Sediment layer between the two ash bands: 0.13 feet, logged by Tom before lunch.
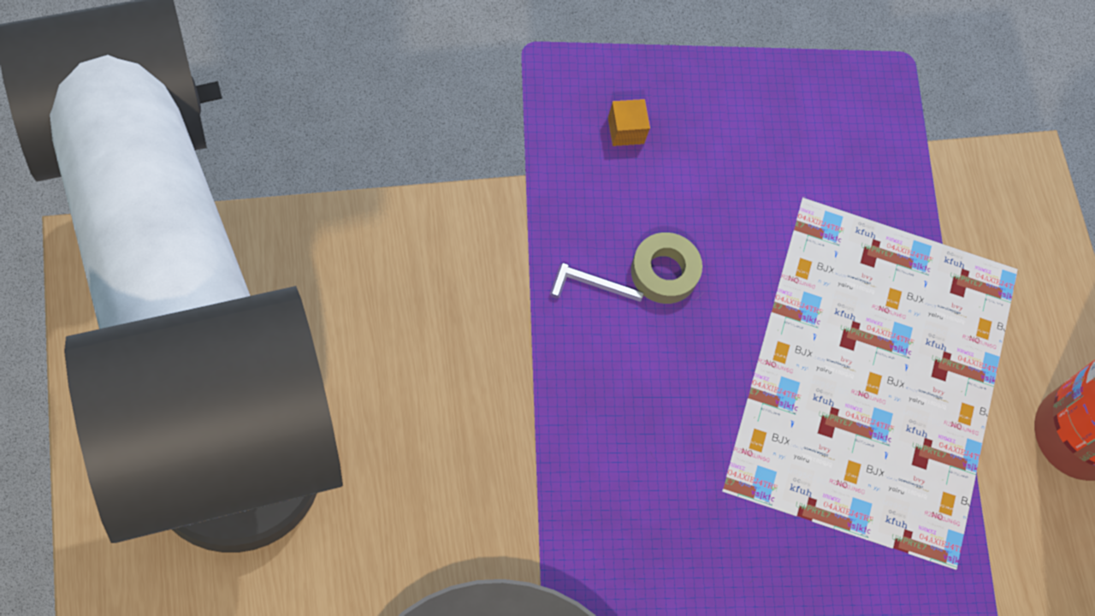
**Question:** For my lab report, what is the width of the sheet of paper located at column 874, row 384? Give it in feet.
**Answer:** 0.7 feet.

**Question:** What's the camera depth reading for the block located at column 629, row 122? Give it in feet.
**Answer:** 4.5 feet.

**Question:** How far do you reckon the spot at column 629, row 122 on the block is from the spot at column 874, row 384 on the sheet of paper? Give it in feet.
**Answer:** 1.1 feet.

